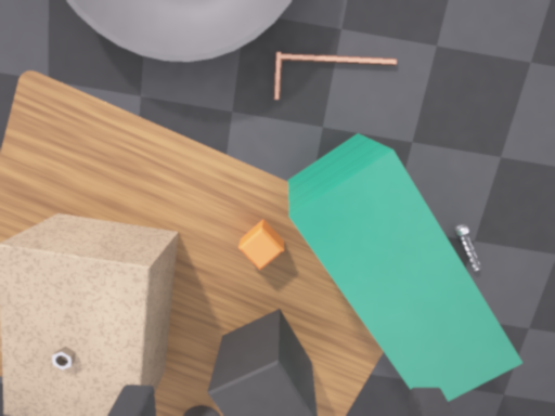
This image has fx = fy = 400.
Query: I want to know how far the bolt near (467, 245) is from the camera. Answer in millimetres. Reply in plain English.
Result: Approximately 249 millimeters.
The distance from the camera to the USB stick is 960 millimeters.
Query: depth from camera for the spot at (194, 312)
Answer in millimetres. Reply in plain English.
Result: I'd say 271 millimeters.
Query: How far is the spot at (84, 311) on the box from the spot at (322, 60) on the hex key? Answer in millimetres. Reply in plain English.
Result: Estimated: 189 millimeters.
